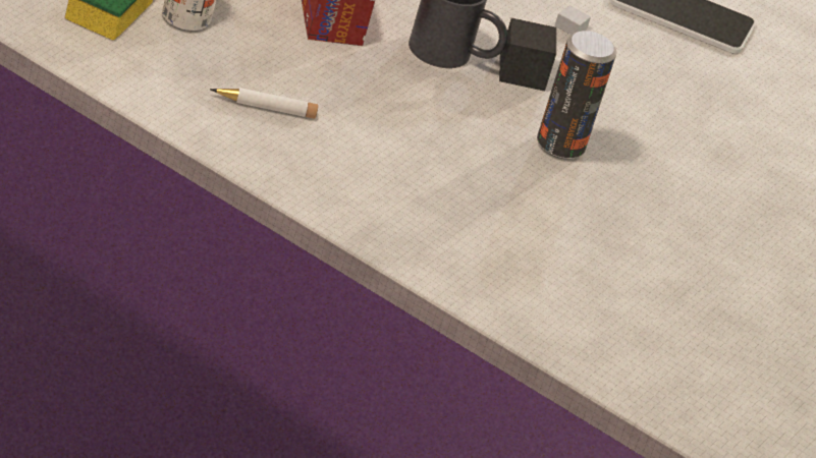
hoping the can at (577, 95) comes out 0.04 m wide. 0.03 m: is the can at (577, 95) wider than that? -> yes
